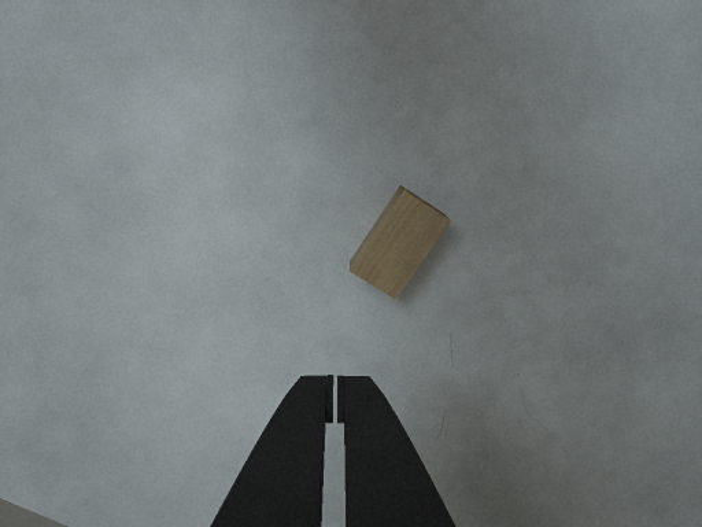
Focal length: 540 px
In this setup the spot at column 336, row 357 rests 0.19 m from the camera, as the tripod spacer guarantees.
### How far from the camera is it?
Relative to the camera, the spot at column 336, row 357 sits at a depth of 0.19 m.

